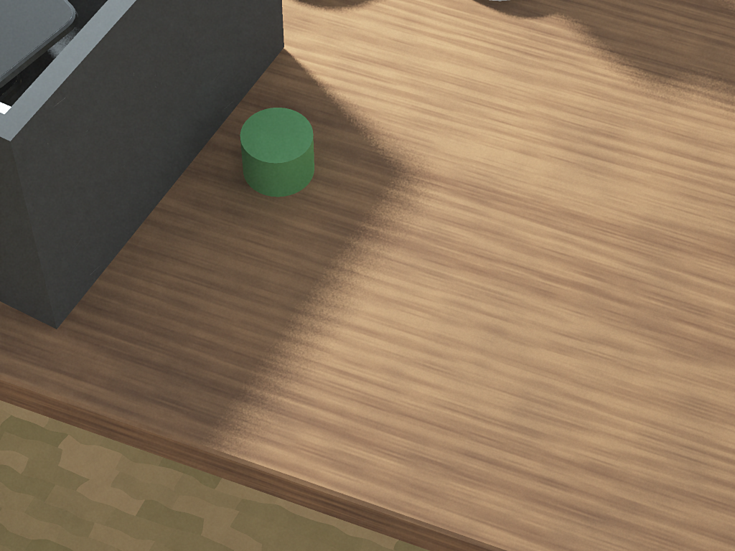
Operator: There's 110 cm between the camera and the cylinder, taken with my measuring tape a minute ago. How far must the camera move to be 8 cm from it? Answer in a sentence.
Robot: That would be 102 cm.
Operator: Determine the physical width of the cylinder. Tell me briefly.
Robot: 4.4 cm
